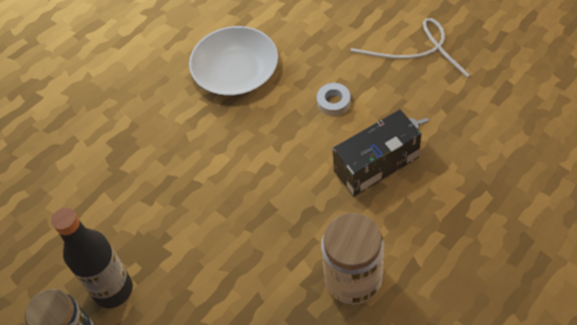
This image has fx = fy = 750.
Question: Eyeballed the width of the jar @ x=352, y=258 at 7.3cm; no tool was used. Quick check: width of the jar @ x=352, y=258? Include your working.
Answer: Distance from the camera: about 102.7 cm
Edges: (322, 258), (382, 258)
Size in pixels = 382 - 322 = 60 px
Actual size = distance from the camera * size in pixels / focal length = 102.7 * 60 / 750 = 8.2 cm
